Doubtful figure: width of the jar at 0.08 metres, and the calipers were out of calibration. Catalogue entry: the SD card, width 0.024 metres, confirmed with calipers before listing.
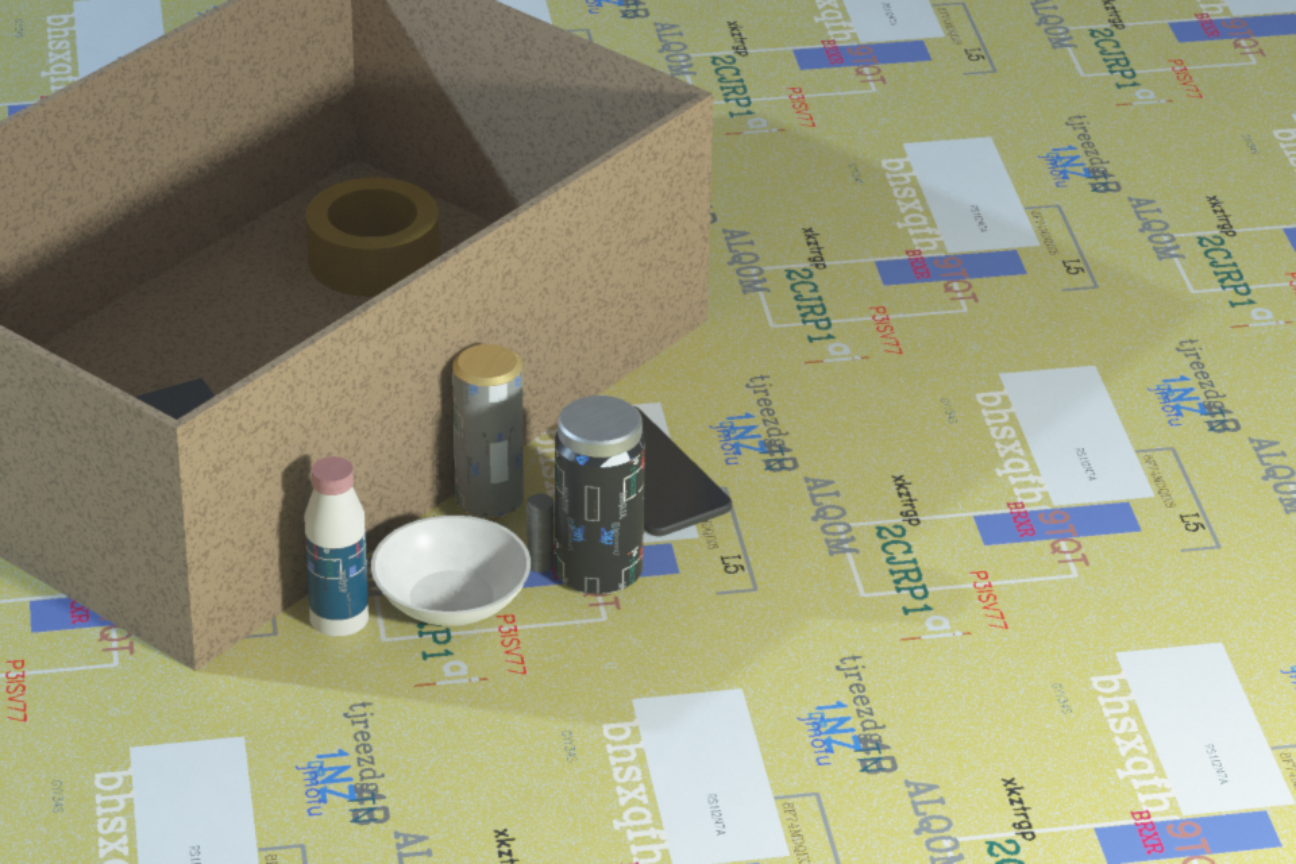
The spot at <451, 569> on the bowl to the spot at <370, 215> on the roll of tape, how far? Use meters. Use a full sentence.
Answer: The distance from the spot at <451, 569> on the bowl to the spot at <370, 215> on the roll of tape is 0.47 metres.
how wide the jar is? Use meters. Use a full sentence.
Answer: The jar has a width of 0.07 metres.
